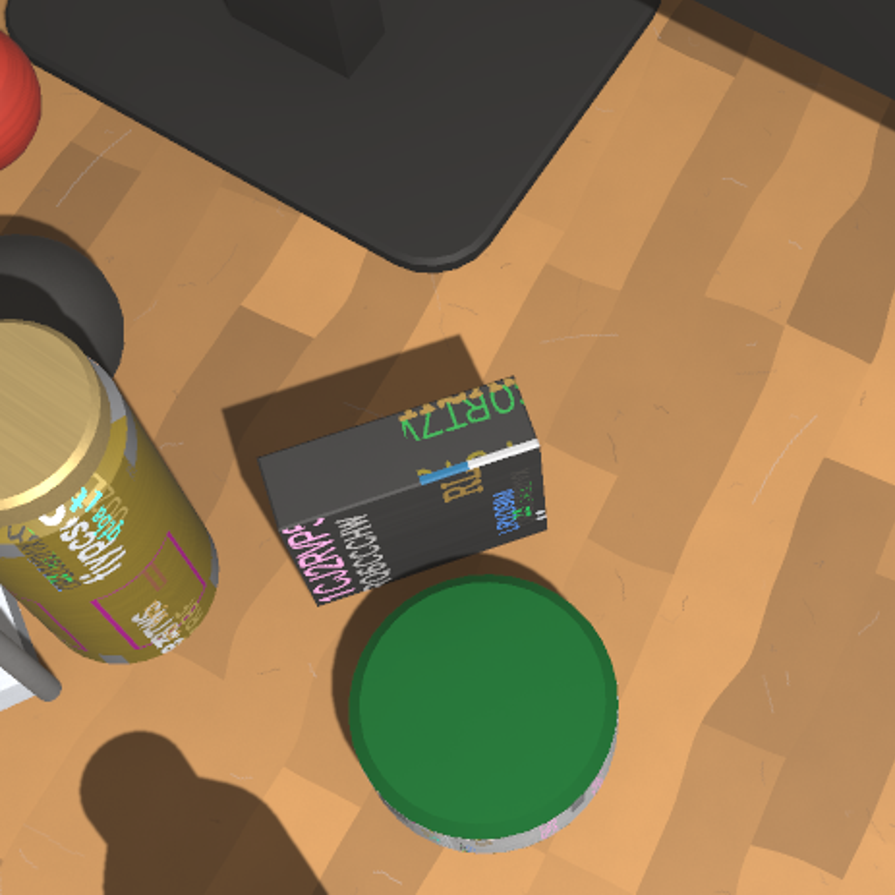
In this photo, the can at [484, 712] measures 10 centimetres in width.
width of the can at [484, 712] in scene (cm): 10
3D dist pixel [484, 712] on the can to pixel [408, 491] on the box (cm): 8.8
